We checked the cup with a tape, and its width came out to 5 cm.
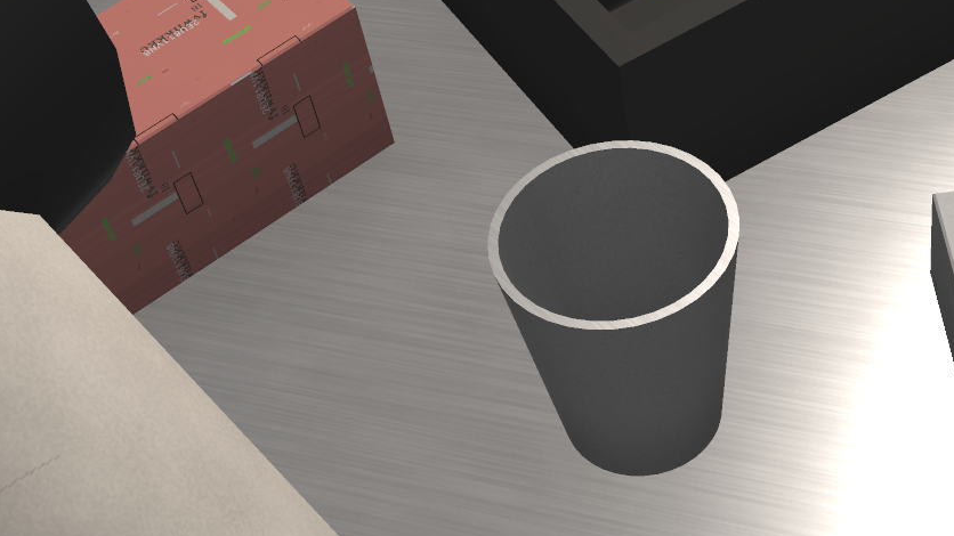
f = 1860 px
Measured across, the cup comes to 5 cm.
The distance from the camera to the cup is 44.6 cm.
